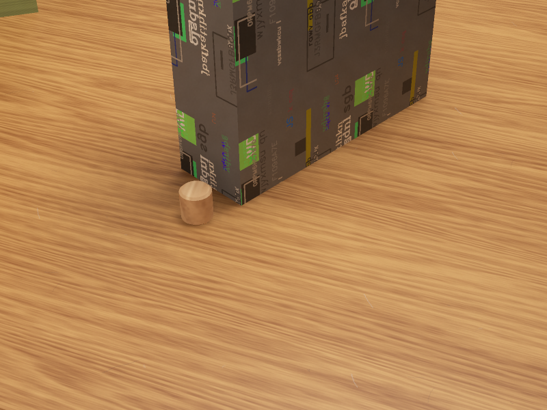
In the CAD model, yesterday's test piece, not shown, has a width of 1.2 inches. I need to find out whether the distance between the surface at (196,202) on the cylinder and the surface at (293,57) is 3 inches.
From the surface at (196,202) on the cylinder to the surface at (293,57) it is 4 inches.
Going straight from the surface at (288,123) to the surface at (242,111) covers 2 inches.
